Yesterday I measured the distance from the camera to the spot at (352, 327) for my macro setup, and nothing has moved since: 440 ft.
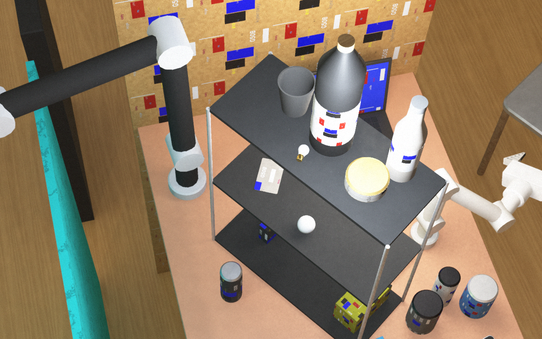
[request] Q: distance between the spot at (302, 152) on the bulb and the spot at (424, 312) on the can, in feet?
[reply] Approx. 2 ft.
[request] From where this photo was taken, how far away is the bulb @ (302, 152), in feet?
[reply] Approx. 6.2 ft.
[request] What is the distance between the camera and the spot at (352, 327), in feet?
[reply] 440 ft can't be right. It looks like about 7.6 ft.
